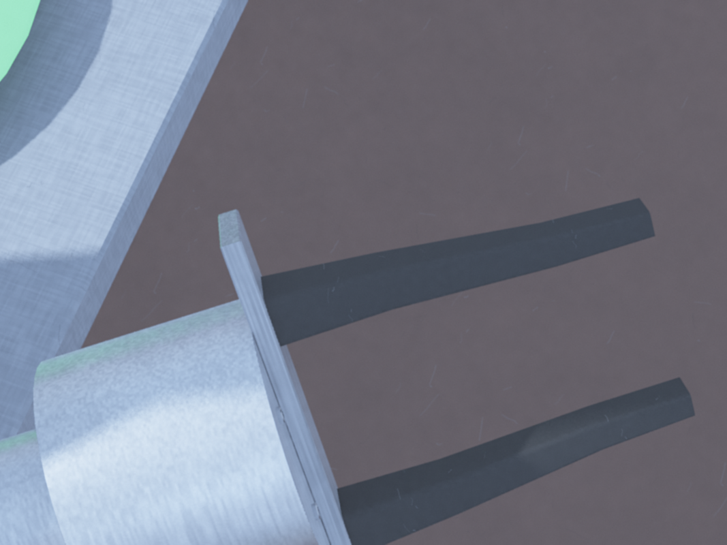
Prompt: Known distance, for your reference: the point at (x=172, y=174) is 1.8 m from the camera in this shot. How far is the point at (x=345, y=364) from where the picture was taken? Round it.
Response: 1.7 m from the camera.

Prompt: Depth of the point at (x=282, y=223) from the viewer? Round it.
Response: 1.77 m from the camera.

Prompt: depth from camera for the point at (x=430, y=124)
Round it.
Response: The depth is 1.83 m.

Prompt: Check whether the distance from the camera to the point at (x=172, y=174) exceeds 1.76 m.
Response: Yes

